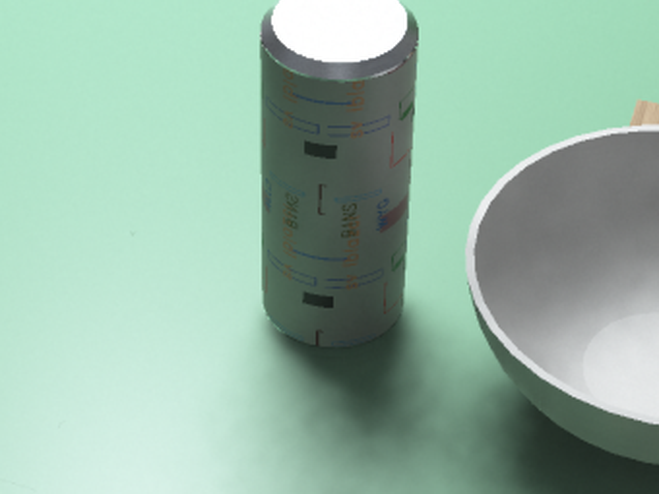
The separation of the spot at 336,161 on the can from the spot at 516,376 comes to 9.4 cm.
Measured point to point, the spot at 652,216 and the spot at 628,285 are 2.8 cm apart.
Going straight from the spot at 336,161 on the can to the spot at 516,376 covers 9.4 cm.
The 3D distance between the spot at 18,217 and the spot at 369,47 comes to 19.9 cm.
